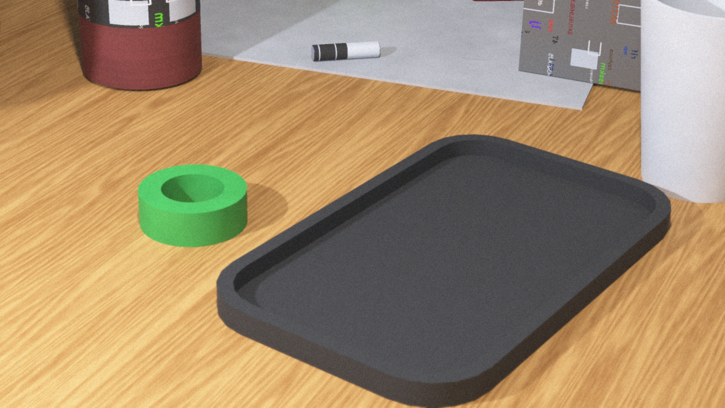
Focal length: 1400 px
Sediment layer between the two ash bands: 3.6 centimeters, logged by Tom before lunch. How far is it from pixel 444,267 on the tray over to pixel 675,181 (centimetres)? 15.3 centimeters
